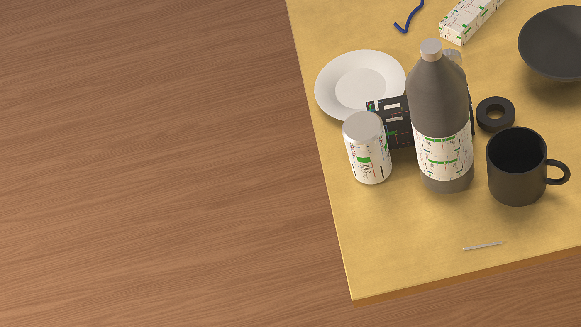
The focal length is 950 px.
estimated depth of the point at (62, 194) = 2.8 m.
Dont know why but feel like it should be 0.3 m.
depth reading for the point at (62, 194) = 2.8 m.
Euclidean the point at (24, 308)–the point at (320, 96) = 1.3 m.
